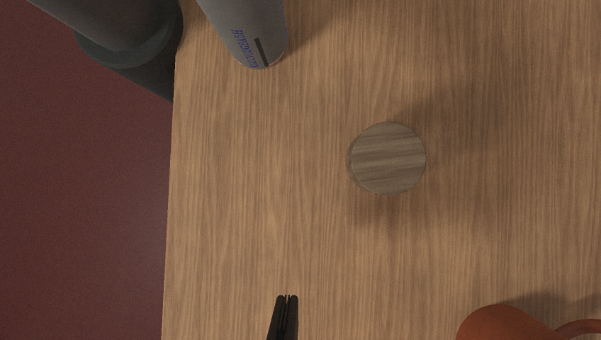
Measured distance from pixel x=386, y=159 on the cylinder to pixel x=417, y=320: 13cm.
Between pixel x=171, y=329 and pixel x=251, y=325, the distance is 6cm.
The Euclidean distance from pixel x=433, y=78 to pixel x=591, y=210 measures 15cm.
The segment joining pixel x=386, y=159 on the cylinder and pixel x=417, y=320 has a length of 13cm.
